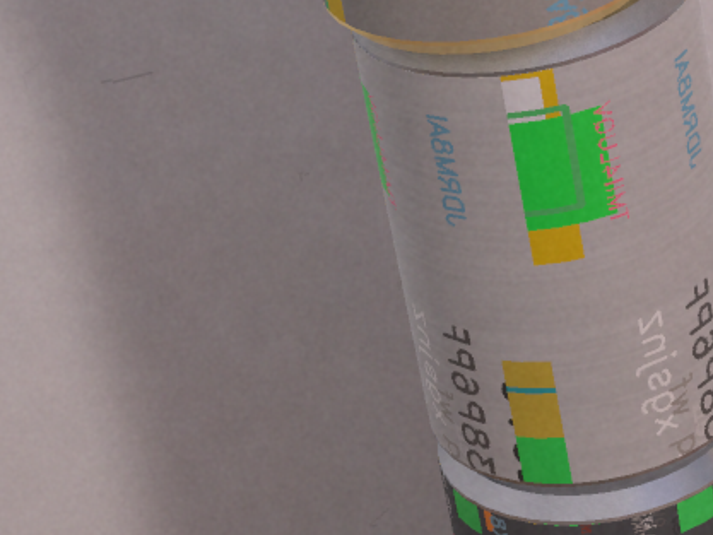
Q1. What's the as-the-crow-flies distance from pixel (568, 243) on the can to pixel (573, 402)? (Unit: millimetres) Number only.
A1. 39

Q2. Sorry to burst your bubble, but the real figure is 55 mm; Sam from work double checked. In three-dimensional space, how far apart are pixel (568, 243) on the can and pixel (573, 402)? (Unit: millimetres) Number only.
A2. 55

